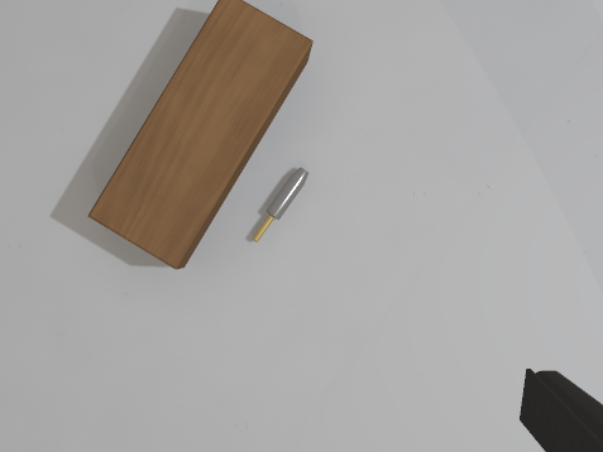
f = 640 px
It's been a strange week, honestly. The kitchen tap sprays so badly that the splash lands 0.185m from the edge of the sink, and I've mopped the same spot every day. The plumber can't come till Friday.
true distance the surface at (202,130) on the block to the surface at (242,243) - 0.075m
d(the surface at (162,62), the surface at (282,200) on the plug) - 0.11m
